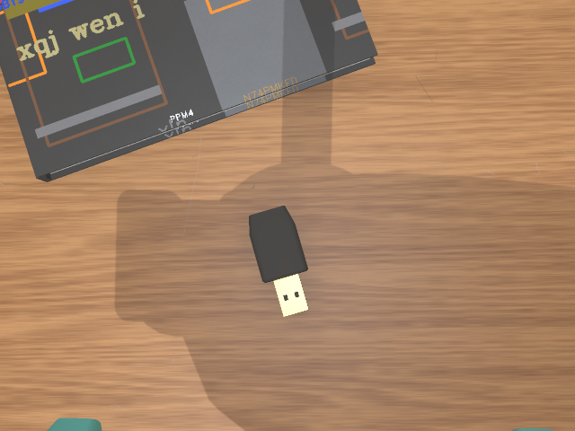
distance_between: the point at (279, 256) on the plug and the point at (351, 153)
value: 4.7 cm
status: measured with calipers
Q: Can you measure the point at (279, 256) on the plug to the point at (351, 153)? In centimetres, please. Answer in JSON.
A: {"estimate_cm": 4.7}
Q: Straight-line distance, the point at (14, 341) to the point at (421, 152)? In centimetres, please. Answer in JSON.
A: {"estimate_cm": 16.1}
